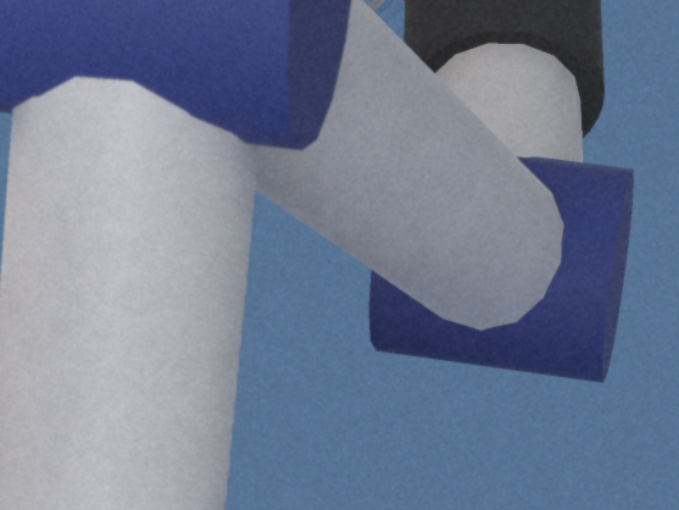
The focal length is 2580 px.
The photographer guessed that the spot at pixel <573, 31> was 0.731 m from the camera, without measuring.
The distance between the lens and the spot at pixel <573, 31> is 0.8 m.
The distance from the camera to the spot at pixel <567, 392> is 2.264 m.
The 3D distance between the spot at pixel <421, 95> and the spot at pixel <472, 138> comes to 0.047 m.
